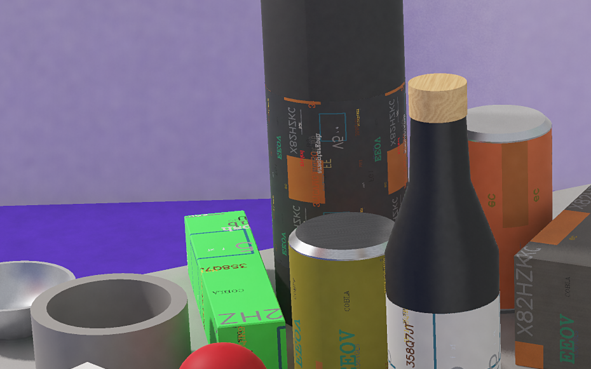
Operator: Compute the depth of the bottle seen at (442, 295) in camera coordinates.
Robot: Roughly 1179 mm
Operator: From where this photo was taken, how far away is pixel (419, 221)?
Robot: Roughly 1178 mm
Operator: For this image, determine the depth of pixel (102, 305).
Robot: Roughly 1430 mm
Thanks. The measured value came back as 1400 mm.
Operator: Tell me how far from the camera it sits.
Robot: 1400 mm
